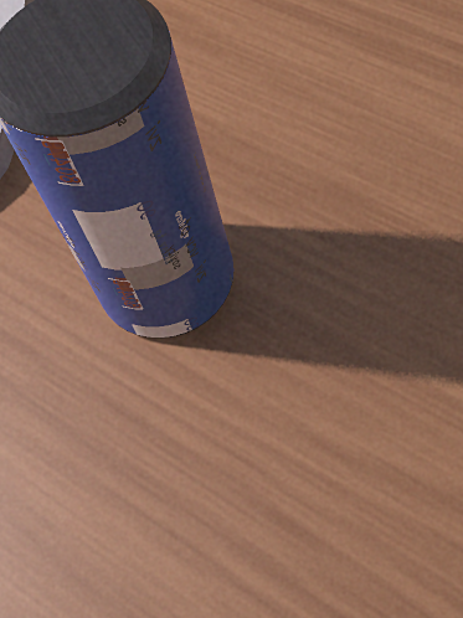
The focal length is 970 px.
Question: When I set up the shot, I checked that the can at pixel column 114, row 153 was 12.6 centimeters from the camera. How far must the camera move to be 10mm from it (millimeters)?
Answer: 116mm

